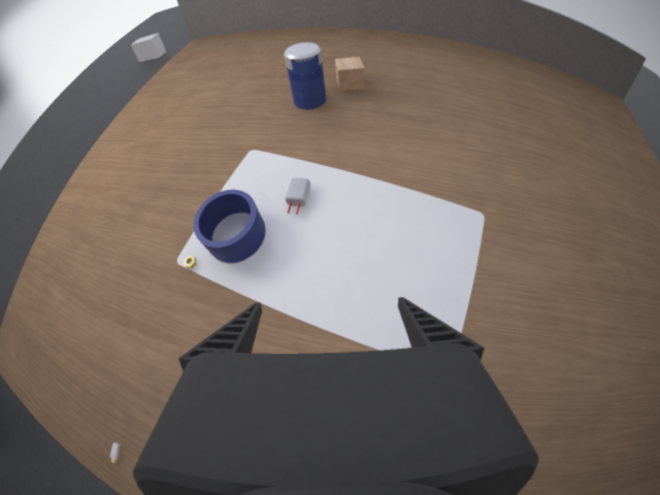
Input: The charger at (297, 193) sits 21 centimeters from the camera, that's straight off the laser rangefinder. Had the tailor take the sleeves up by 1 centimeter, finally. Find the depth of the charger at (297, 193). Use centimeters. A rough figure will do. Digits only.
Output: 21
